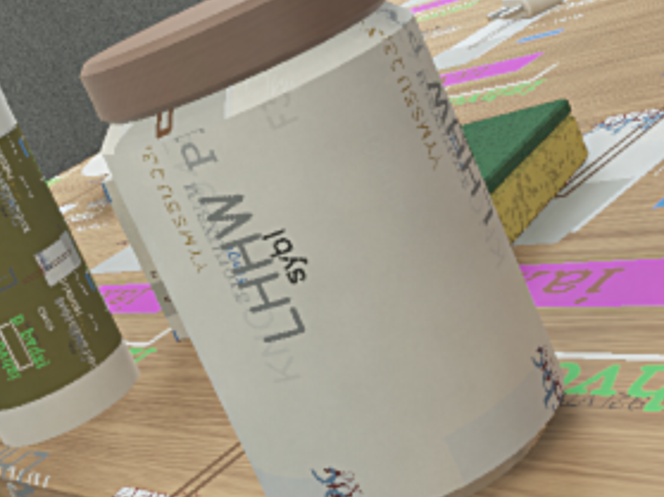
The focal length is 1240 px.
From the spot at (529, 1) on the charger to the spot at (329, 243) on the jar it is 0.59m.
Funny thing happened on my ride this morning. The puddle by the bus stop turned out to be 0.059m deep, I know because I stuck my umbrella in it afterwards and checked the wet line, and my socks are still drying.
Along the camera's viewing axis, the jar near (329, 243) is 0.26m out.
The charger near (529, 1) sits 0.812m from the camera.
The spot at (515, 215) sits 0.428m from the camera.
